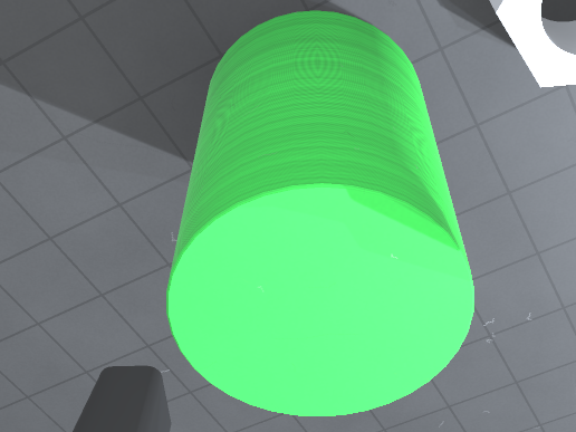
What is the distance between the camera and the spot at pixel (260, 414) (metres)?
0.283 m

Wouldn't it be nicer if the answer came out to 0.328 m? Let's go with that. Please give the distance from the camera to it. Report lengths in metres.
0.283 m

